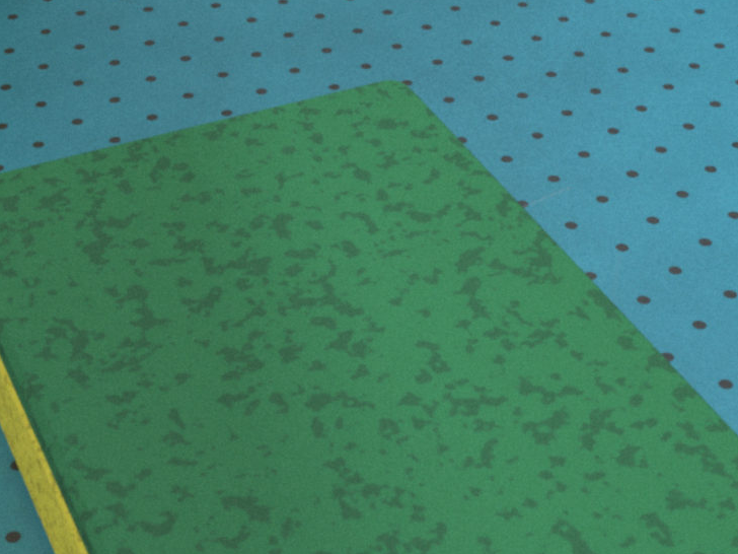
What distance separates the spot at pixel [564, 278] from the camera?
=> 19.9 cm
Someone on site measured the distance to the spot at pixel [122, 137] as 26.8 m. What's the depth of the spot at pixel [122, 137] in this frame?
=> I think there's been a mix-up: it looks like 26.8 cm, not 26.8 m.
